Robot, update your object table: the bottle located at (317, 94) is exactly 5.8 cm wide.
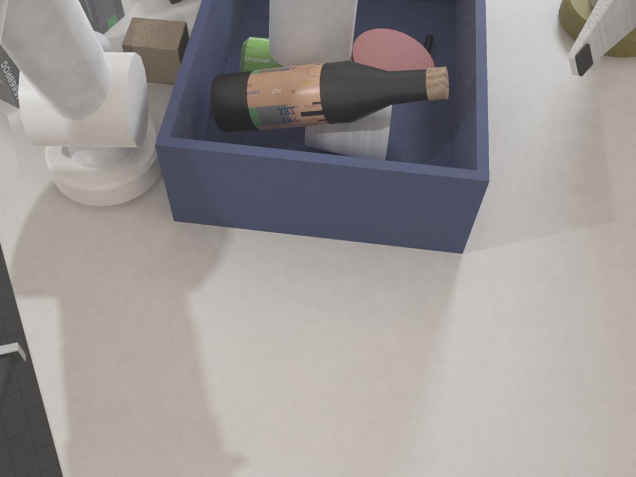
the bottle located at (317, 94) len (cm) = 23.3
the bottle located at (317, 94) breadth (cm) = 5.8
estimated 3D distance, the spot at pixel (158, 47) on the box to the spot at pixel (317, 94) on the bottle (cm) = 23
